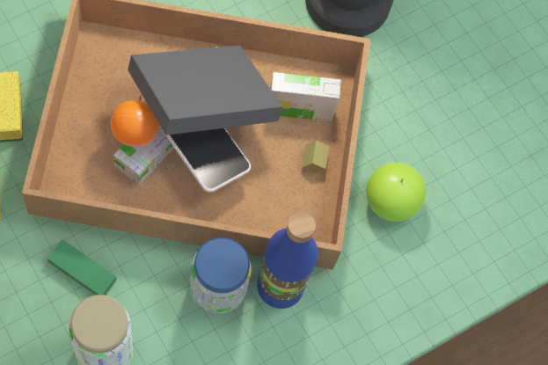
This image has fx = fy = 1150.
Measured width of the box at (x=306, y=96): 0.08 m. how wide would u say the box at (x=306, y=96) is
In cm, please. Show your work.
Real size = 8.0 cm (from the question)
There's nothing to calculate: the width is 8.0 cm.
